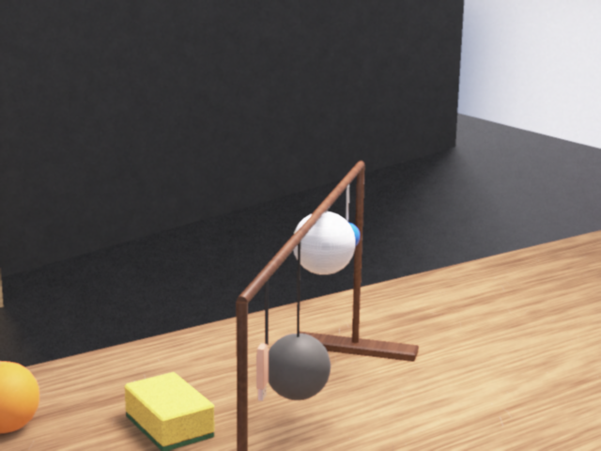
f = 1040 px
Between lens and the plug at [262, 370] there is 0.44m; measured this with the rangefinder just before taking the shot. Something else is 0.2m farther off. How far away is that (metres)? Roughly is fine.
0.64
